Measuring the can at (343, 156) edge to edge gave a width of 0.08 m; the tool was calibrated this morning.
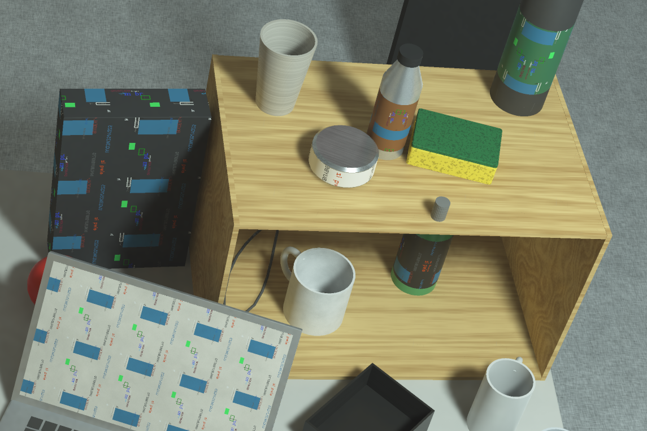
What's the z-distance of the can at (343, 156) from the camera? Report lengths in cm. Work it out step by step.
Physical size ≈ 8.0 cm (your figure)
Opposite edges: (310, 147), (375, 165)
Size in the image = √((375 − 310)² + (165 − 147)²) = 67 px
Focal length ≈ 1530 px
Distance = focal length × physical size / size in the image = 1530 × 8.0 / 67 = 182.7 cm
